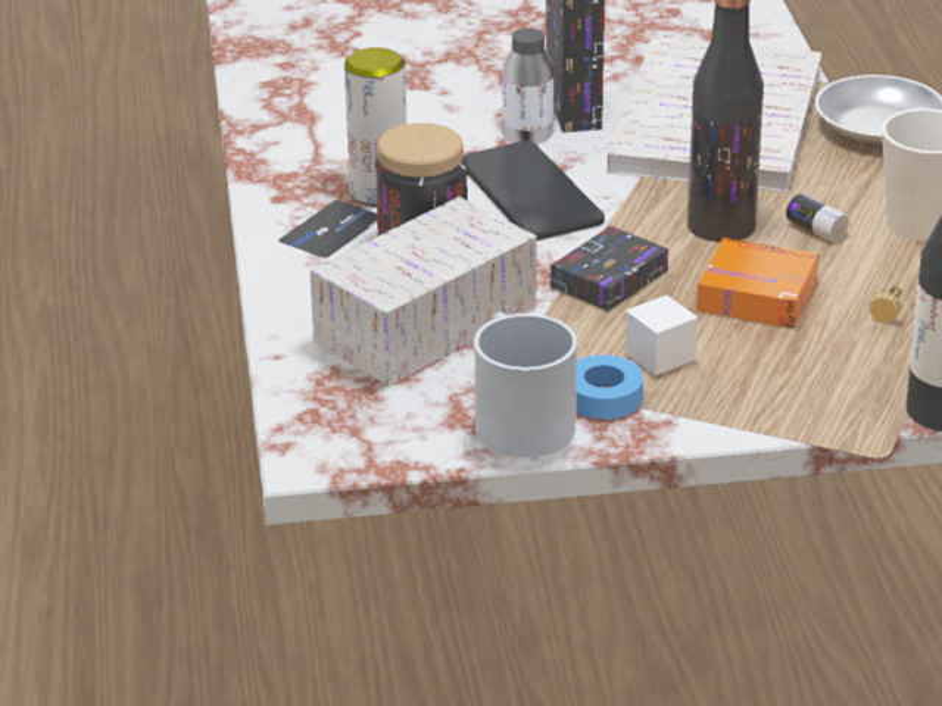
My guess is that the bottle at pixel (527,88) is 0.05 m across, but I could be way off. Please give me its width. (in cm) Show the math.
Depth ≈ 229.0 cm
Edges: (502, 86), (552, 86)
Apparent span = 552 - 502 = 50 px
Focal length ≈ 2520 px
Physical span = depth * apparent span / focal length = 229.0 * 50 / 2520 = 4.5 cm
